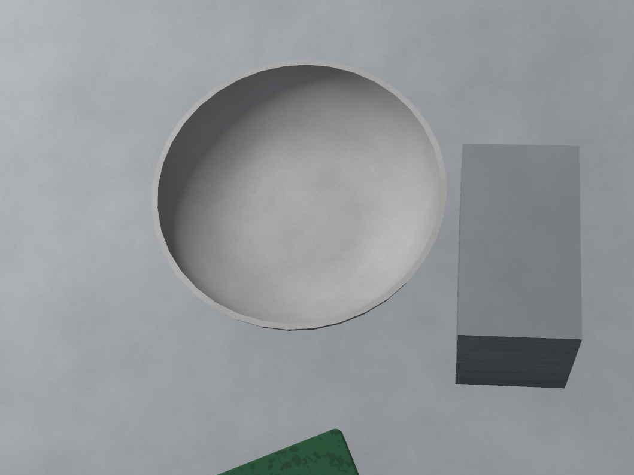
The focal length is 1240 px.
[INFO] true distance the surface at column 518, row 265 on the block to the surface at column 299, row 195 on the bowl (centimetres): 14.7
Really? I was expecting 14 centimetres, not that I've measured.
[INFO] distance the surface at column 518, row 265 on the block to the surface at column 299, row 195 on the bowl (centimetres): 14.7
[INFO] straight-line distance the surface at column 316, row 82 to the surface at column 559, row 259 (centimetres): 17.4
